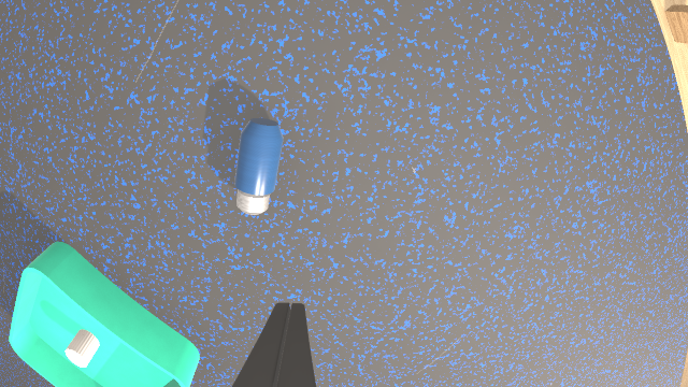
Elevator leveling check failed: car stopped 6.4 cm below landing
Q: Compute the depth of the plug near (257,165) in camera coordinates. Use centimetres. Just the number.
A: 16.7
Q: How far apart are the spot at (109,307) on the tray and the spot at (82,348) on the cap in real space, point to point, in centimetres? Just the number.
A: 7.7
